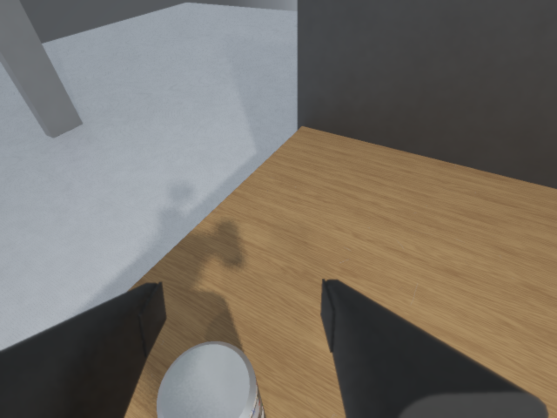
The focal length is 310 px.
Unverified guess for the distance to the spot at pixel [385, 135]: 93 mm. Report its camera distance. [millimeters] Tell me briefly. 612 mm.
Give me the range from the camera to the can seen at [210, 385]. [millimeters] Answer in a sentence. I'd estimate 206 mm.
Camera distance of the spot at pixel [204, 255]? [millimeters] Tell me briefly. Roughly 442 mm.
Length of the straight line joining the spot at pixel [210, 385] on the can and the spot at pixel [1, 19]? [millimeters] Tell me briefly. About 2280 mm.
